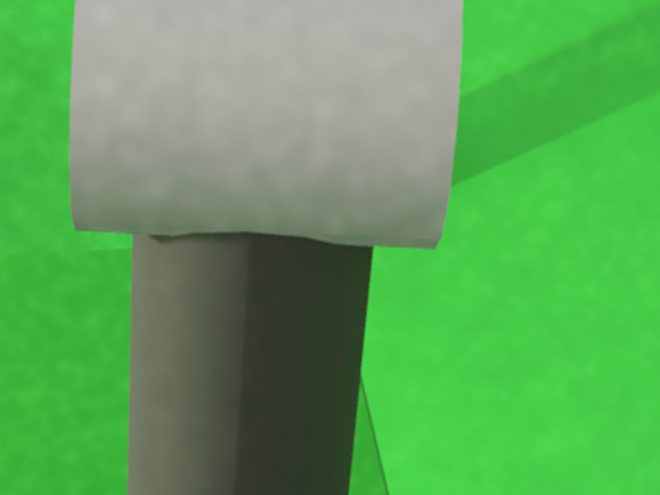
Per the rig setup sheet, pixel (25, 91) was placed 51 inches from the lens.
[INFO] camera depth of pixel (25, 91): 51 inches
